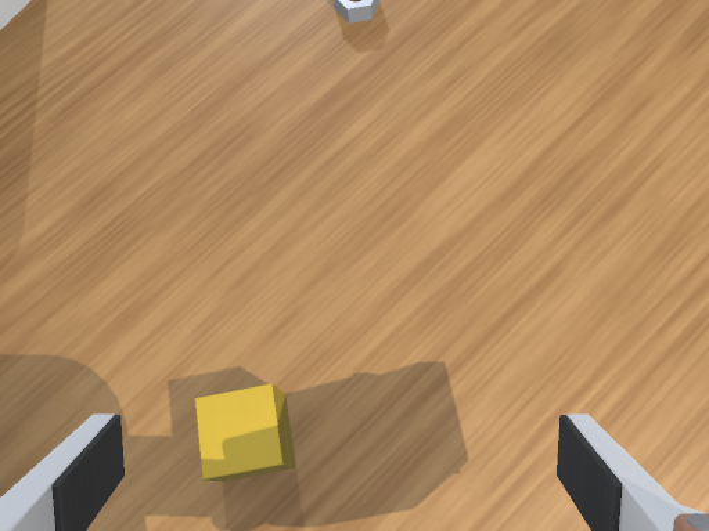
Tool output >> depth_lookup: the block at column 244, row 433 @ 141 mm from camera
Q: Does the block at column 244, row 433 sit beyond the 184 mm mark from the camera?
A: No.
